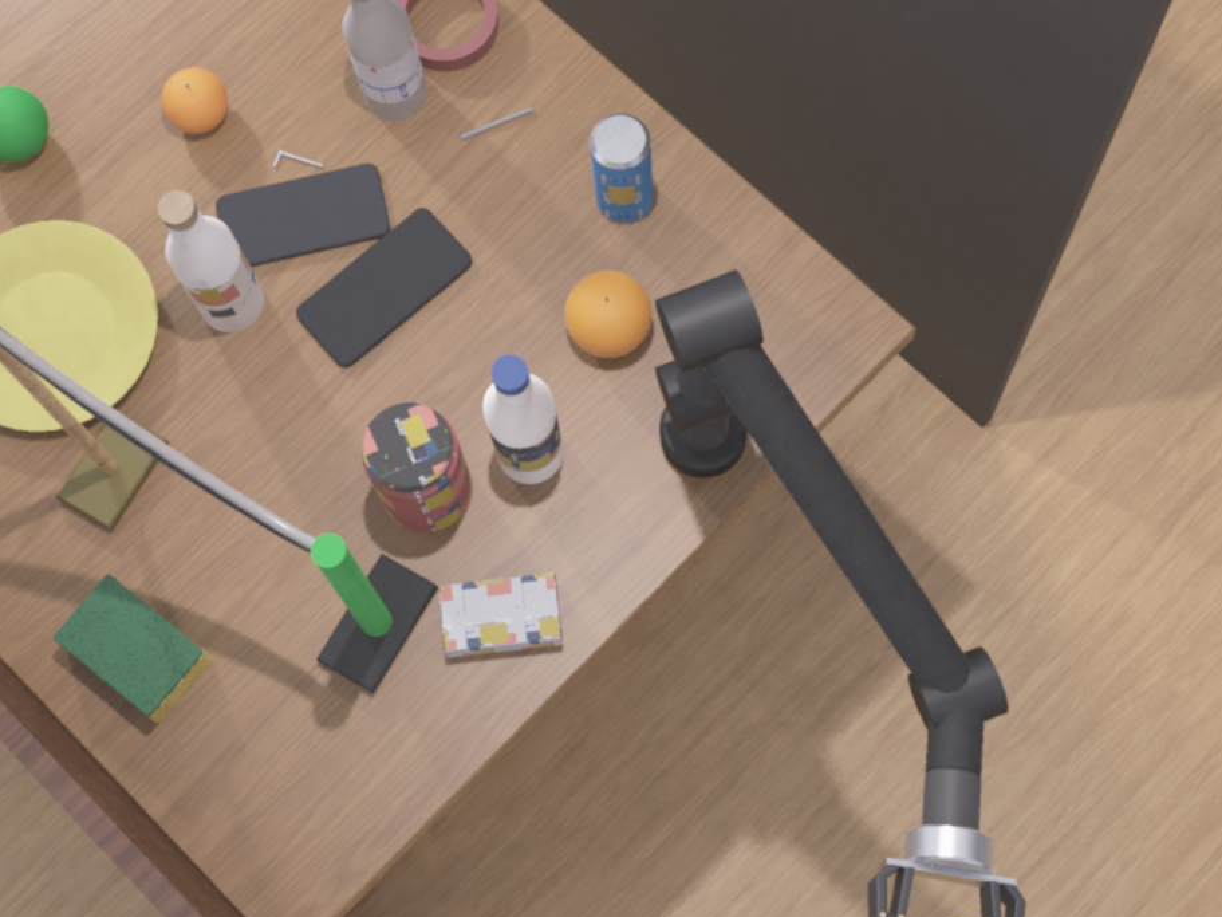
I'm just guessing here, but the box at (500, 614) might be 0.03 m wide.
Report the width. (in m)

Around 0.06 m

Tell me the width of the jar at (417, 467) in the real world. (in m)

Around 0.08 m

